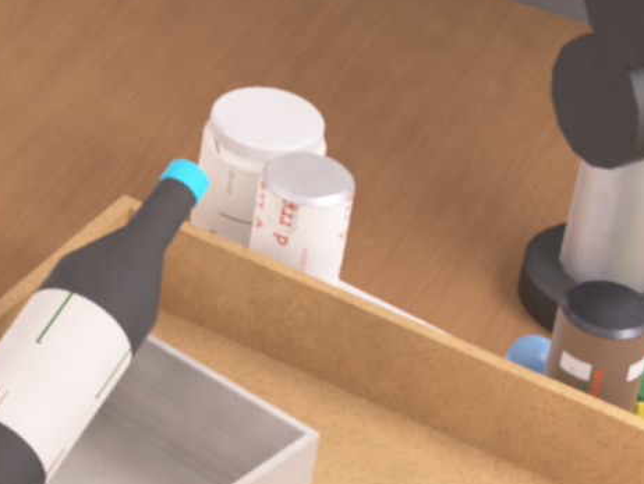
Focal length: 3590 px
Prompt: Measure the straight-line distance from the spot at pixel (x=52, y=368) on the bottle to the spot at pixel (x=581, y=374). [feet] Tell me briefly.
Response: About 1.3 feet, straight-line.

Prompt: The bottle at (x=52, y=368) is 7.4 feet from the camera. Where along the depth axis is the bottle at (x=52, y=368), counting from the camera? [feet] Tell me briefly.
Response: 7.4 feet from the camera.

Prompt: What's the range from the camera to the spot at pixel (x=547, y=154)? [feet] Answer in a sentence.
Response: That's 9.2 feet.

